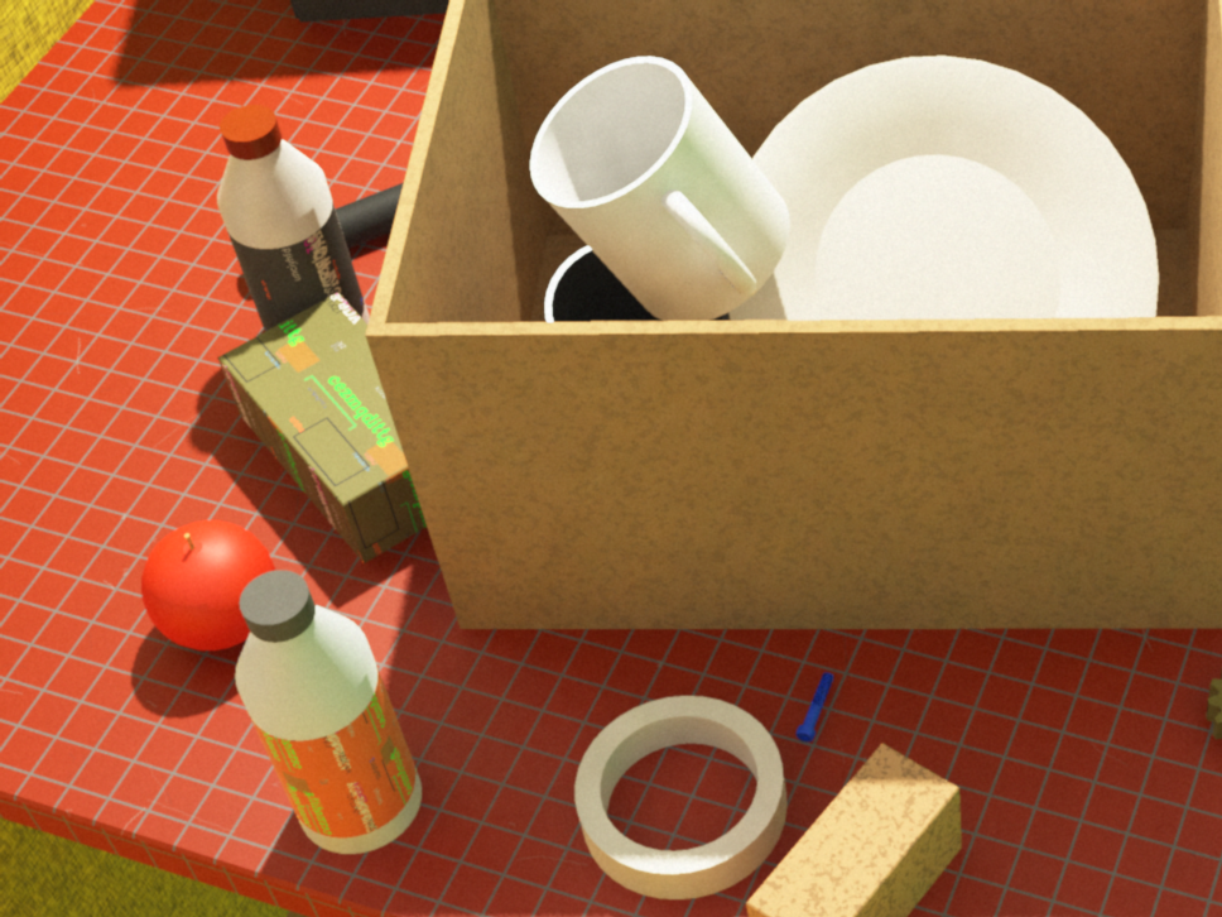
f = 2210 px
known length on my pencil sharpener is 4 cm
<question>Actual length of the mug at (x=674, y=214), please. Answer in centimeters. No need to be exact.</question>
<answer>13 cm</answer>
